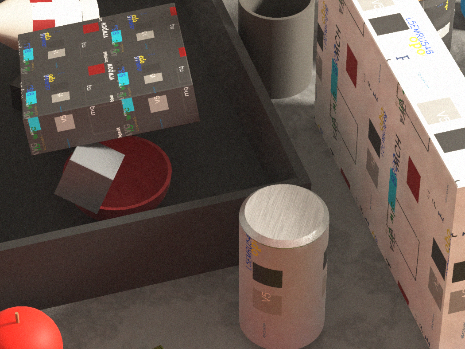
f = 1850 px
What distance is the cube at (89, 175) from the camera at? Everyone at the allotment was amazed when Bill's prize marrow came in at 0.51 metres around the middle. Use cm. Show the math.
Actual size: about 3.8 cm
Edges: (67, 164), (111, 184)
Size in pixels = sqrt((111 - 67)^2 + (184 - 164)^2) = 48 px
Distance from the camera = focal length * actual size / size in pixels = 1850 * 3.8 / 48 = 146.5 cm
